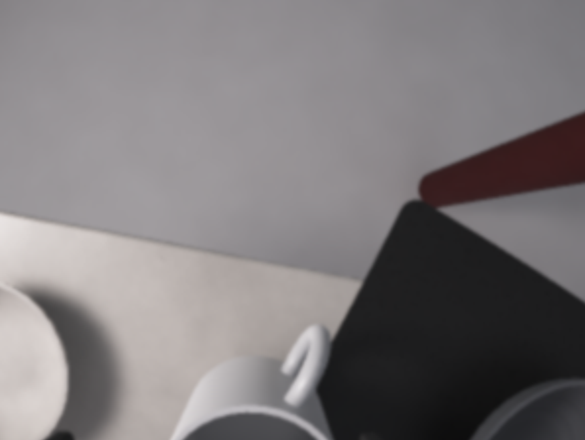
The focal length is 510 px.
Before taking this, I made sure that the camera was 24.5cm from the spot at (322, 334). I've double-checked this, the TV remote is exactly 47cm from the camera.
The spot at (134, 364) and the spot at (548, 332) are 28.2cm apart.
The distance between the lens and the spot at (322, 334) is 24.5cm.
